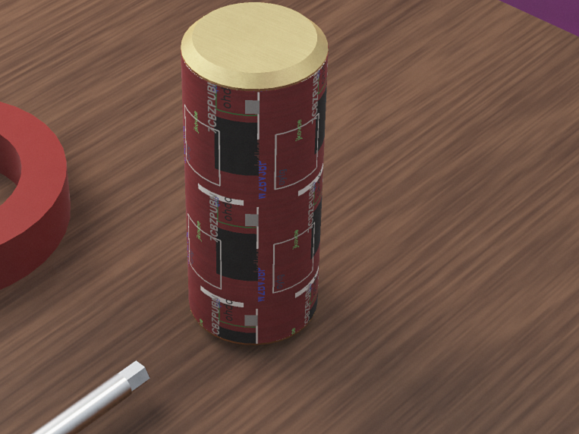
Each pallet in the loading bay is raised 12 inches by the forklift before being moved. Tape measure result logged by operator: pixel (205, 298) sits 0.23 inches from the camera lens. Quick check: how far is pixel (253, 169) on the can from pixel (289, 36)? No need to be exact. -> 2 inches
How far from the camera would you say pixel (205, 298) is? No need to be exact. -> About 24 inches, going by the photo. Is 0.23 inches a typo?
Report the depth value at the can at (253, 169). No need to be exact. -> 22 inches
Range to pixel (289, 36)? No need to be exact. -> 22 inches
